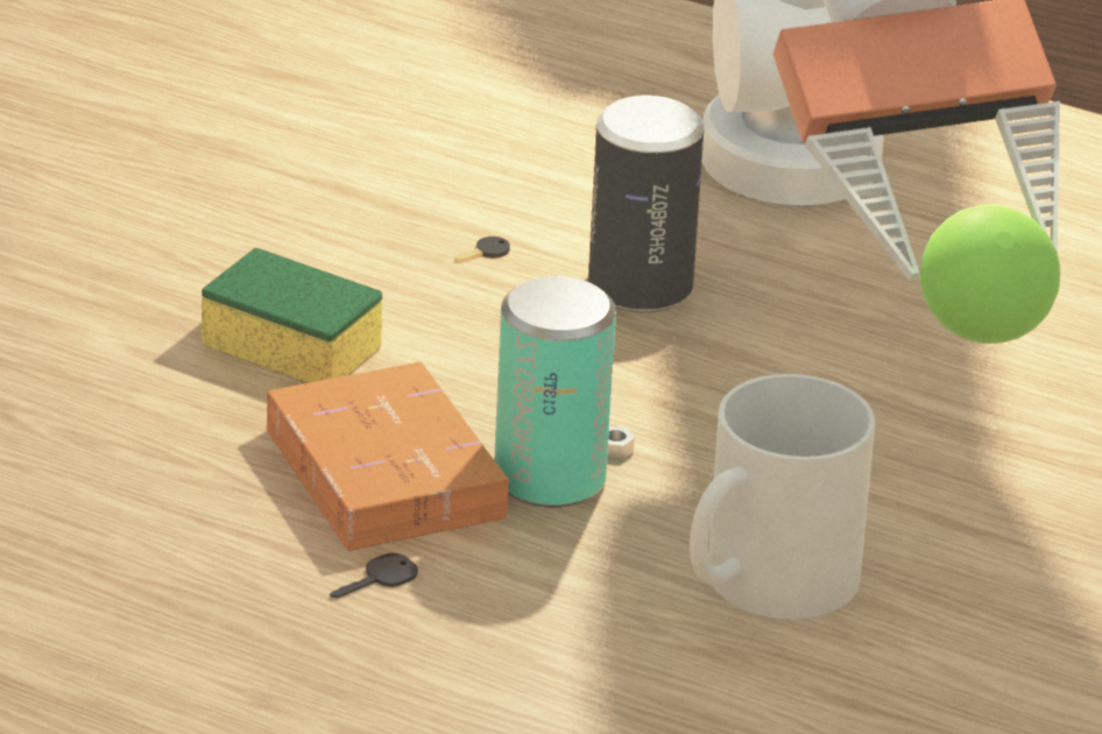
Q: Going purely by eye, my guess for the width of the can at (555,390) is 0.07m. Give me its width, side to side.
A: About 0.06m.
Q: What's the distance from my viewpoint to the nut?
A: About 2.73m.
